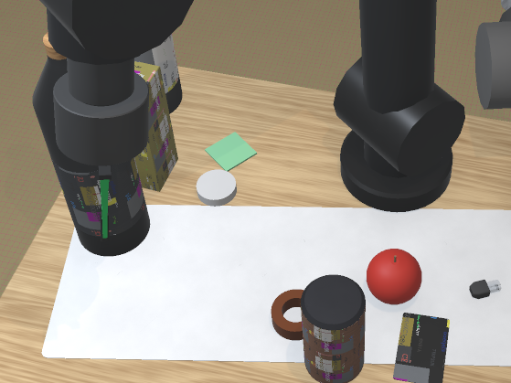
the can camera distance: 95.2 cm
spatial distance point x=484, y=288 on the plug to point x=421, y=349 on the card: 10.5 cm
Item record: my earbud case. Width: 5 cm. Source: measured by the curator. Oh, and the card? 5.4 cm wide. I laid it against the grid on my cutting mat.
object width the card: 5.4 cm
